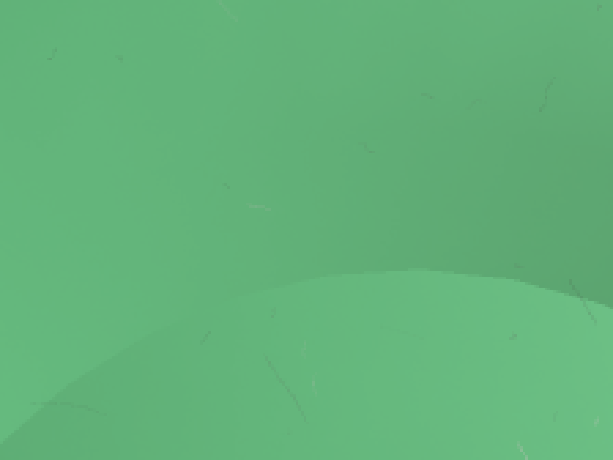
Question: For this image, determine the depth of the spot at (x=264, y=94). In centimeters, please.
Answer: About 15.5 centimeters

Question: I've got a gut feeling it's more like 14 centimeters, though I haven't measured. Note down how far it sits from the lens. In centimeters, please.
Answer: About 15.5 centimeters

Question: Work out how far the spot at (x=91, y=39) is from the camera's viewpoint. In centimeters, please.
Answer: About 15.6 centimeters

